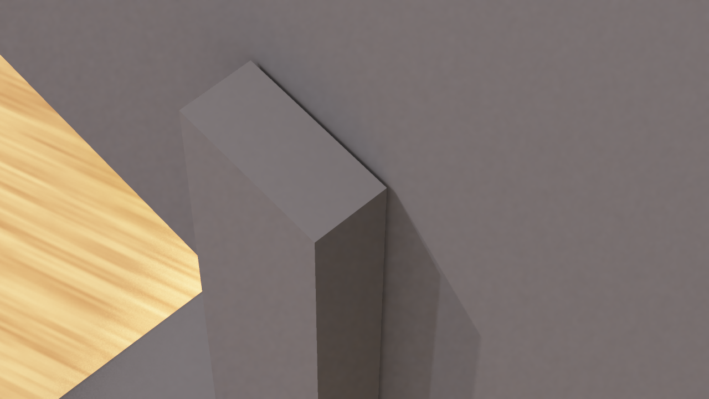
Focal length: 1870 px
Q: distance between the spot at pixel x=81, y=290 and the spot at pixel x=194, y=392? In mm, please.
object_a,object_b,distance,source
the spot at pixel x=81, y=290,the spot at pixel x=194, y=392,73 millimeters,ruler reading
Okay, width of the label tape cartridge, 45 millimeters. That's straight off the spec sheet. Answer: 73 millimeters
